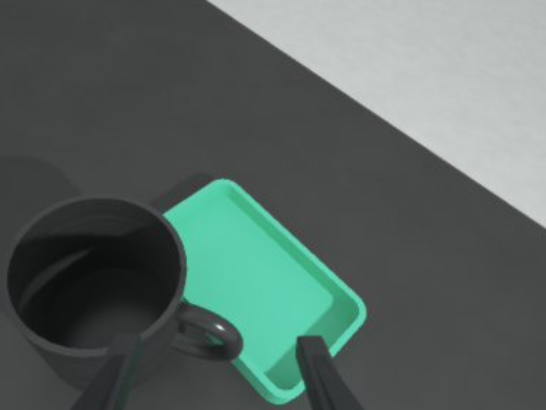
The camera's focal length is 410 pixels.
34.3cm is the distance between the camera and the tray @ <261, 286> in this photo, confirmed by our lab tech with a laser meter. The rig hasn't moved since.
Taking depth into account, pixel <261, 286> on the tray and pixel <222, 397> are 9.3cm apart.
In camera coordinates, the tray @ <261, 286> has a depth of 34.3cm.
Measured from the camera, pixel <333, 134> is 47.8cm away.
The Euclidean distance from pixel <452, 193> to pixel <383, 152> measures 8.4cm.
